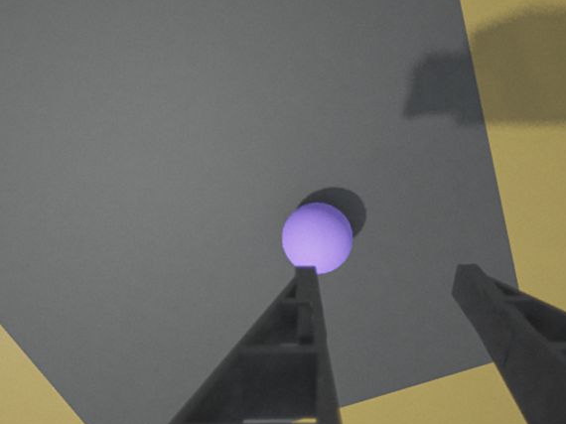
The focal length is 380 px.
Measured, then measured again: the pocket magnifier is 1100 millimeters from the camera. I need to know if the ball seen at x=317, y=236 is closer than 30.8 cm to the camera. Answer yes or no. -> Yes
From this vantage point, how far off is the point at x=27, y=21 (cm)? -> 20.4
